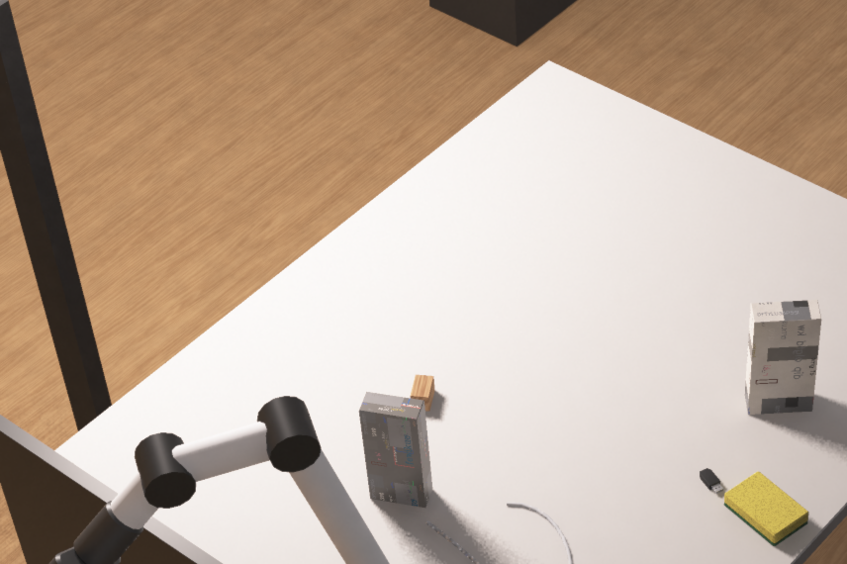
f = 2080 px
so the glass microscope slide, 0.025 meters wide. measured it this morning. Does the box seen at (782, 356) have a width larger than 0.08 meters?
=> Yep.
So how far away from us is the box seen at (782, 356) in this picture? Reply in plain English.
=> Estimated at 2.86 meters.
